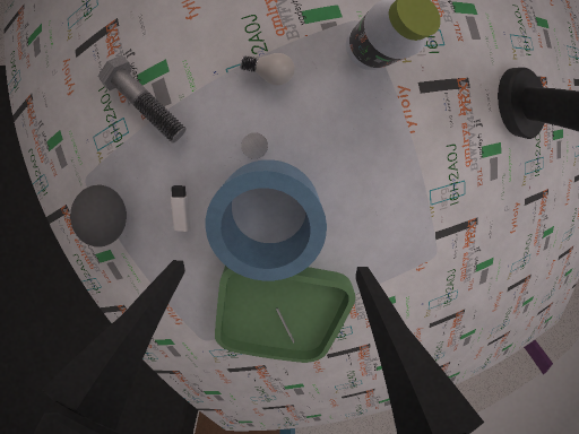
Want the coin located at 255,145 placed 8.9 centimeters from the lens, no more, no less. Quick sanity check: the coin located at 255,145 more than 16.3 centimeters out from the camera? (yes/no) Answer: yes
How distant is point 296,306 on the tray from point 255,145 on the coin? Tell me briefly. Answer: About 19.9 centimeters apart.
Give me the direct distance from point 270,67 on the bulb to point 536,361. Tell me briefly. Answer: Just about 236.9 centimeters.
